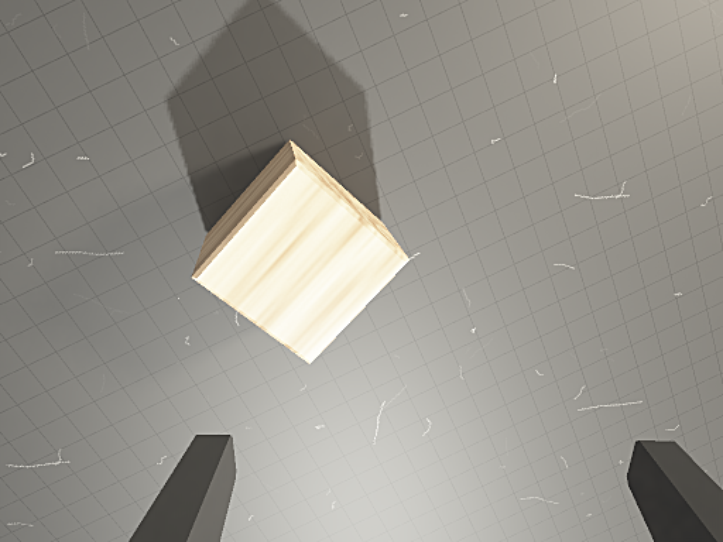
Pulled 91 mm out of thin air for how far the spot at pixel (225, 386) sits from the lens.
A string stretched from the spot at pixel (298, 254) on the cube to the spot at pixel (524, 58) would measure 123 mm.
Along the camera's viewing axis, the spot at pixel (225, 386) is 254 mm out.
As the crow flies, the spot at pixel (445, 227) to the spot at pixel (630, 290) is 99 mm.
